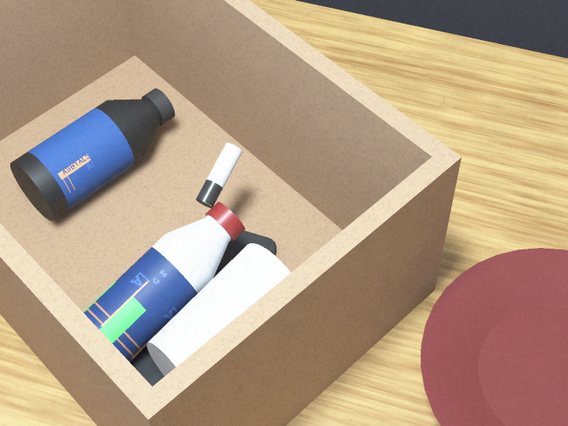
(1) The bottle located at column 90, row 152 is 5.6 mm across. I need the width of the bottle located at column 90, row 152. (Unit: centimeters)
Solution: I think there's been a mix-up: it looks like 5.6 cm, not 5.6 mm.
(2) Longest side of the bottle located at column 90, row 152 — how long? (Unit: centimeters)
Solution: 14.3 cm
